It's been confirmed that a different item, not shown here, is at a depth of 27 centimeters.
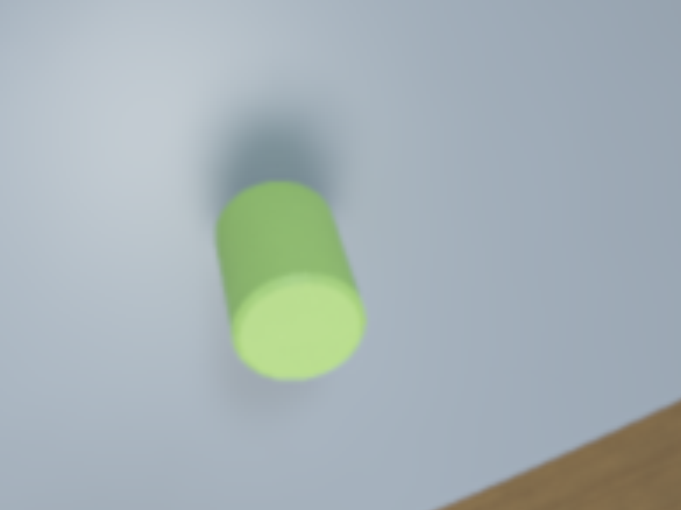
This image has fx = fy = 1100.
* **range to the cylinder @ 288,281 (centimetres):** 18
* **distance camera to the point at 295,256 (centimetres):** 18
